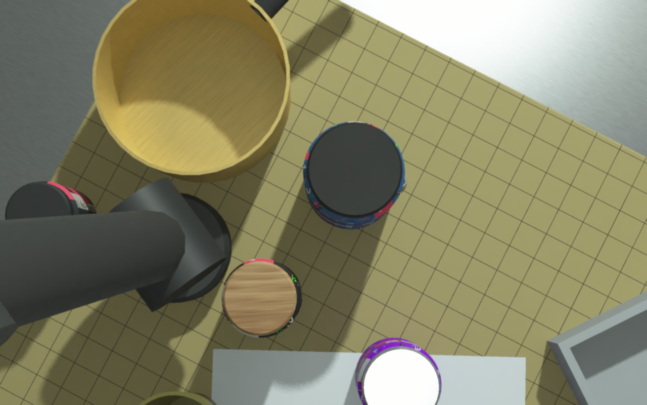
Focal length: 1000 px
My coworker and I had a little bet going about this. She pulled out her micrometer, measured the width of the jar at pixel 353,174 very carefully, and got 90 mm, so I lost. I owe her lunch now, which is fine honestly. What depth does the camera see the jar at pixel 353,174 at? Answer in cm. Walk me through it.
True size: about 9.0 cm, as given
Opposite edges: (315, 211), (389, 136)
Apparent size = sqrt((389 - 315)^2 + (211 - 136)^2) = 105 px
Distance = focal length * true size / apparent size = 1000 * 9.0 / 105 = 85.7 cm
